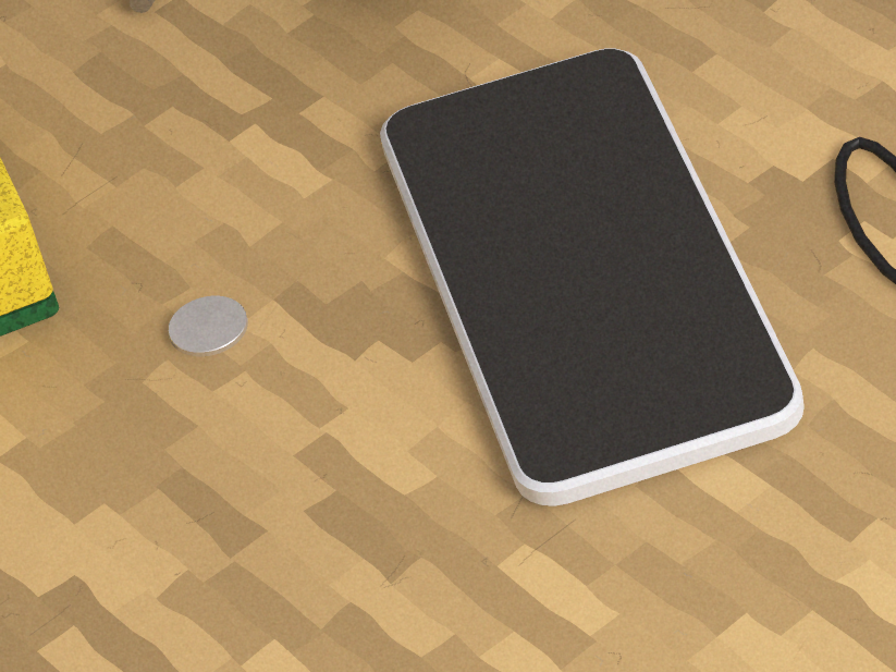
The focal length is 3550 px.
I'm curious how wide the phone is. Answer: 77 millimeters
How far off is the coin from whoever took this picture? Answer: 953 millimeters
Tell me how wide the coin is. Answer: 21 millimeters
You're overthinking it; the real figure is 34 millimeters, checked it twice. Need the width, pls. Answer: 34 millimeters
